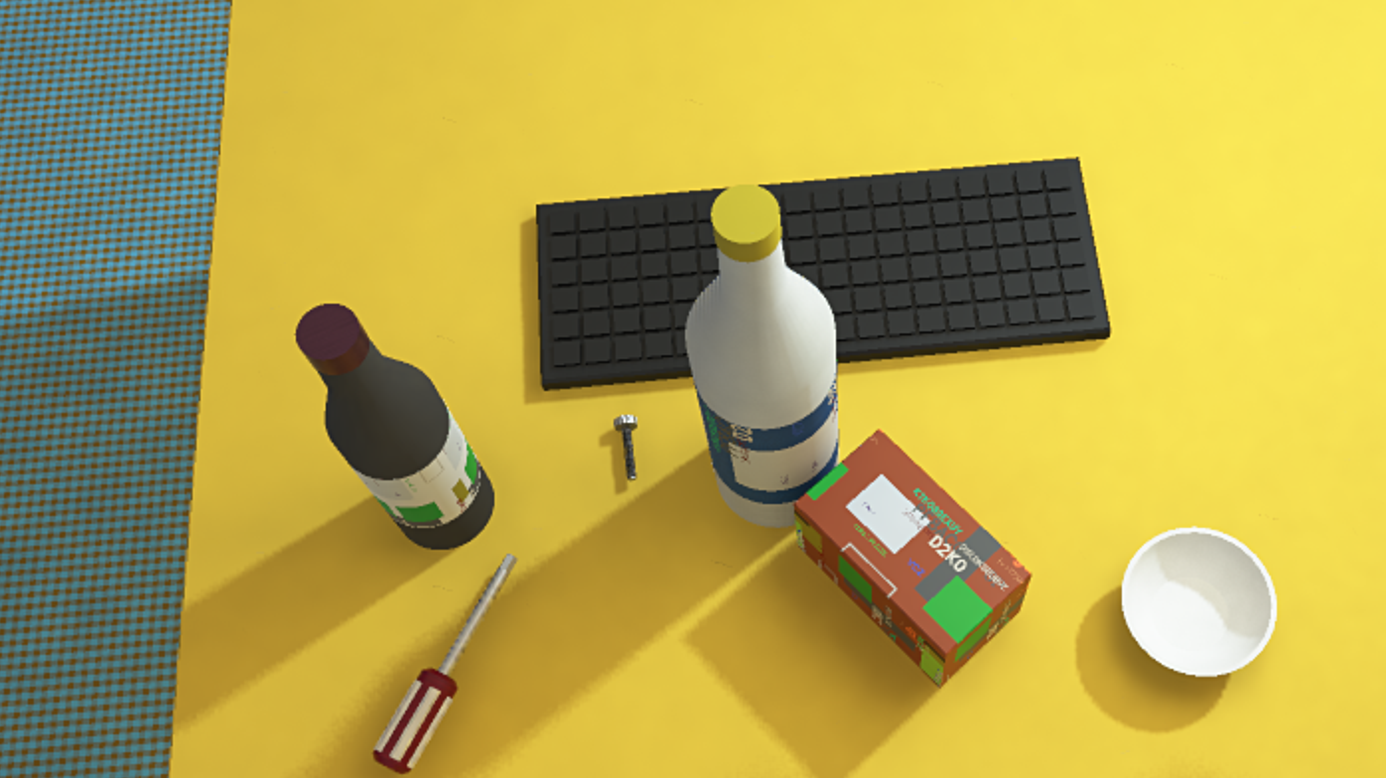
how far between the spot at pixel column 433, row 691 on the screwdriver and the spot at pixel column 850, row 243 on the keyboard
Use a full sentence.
The 3D distance between the spot at pixel column 433, row 691 on the screwdriver and the spot at pixel column 850, row 243 on the keyboard comes to 14.8 inches.
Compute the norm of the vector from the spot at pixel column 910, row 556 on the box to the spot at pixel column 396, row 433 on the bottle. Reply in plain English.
Straight-line distance, the spot at pixel column 910, row 556 on the box to the spot at pixel column 396, row 433 on the bottle: 11 inches.
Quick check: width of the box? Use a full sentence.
Measured across, the box comes to 3.2 inches.
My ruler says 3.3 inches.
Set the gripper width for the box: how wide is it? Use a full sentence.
The physical width of the box comes out to 3.3 inches.
